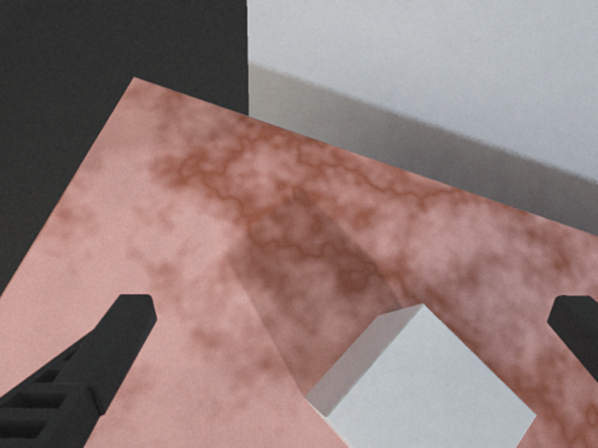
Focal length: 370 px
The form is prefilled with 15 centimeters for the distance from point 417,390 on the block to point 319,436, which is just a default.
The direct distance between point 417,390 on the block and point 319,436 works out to 5.9 centimeters.
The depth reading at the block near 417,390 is 11.6 centimeters.
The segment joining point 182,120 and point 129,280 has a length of 8.6 centimeters.
